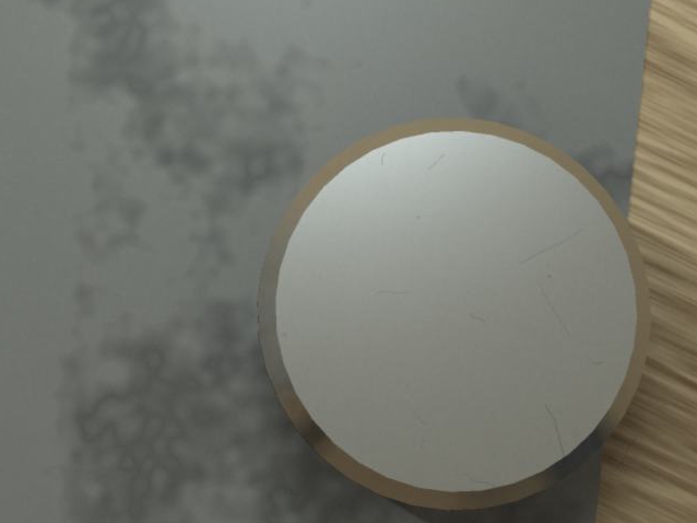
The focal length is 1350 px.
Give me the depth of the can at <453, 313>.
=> 28.7 cm
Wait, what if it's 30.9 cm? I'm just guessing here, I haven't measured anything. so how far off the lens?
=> 28.7 cm
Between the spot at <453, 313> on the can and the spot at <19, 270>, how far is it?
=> 10.7 cm
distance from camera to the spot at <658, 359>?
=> 32.2 cm
